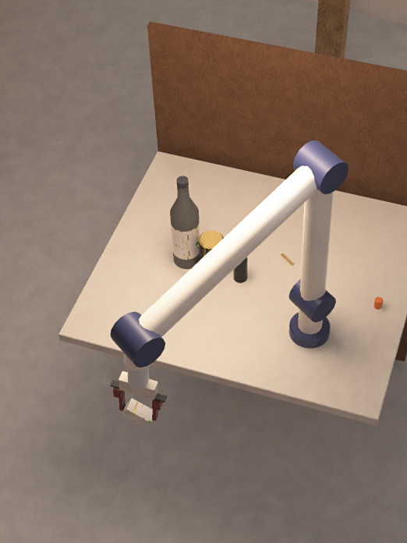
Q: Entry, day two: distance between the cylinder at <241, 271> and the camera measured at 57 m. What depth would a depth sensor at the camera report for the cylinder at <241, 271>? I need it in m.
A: 57 m can't be right. It looks like about 2.62 m.
